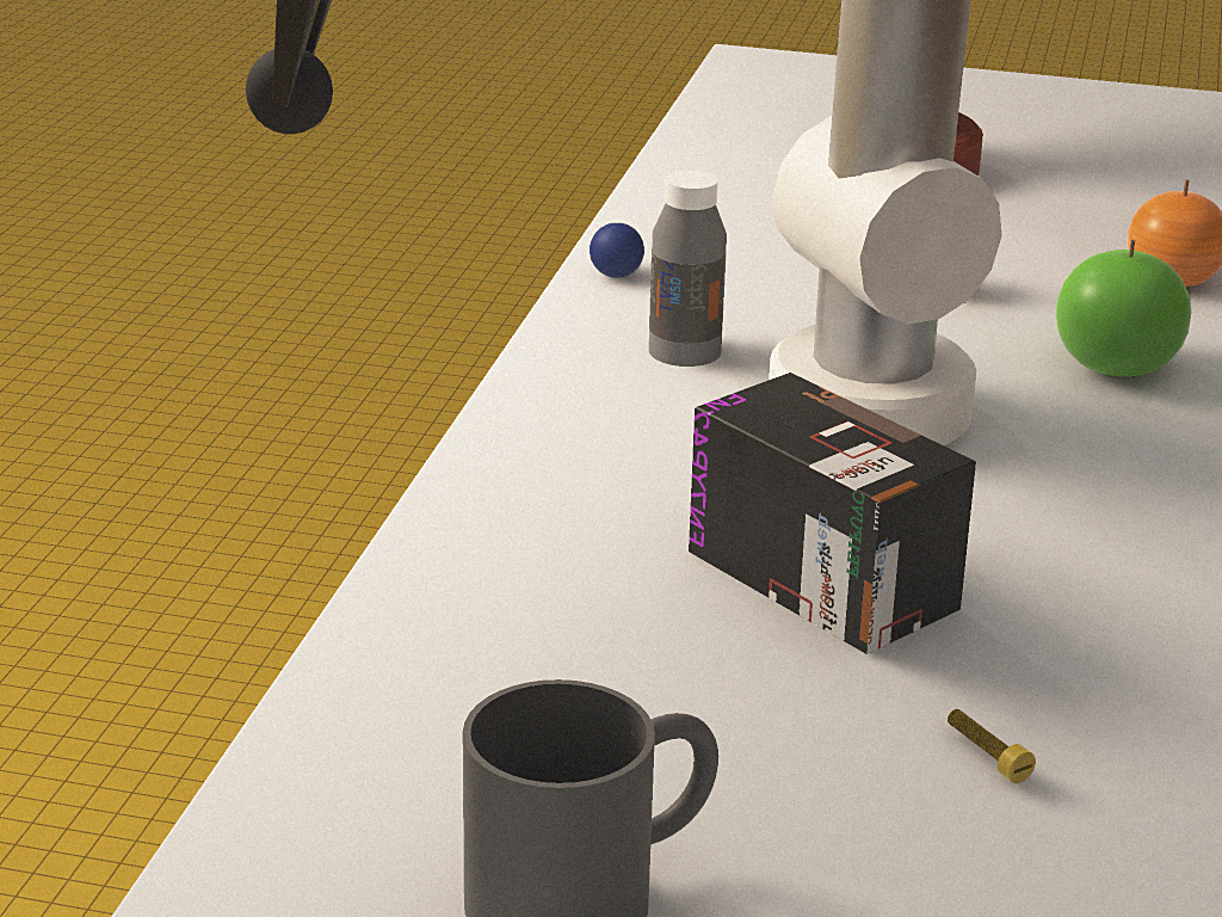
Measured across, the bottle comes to 4 centimetres.
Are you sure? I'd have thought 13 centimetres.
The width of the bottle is 4 centimetres.
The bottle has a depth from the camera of 134 centimetres.
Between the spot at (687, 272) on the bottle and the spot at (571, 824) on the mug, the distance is 54 centimetres.
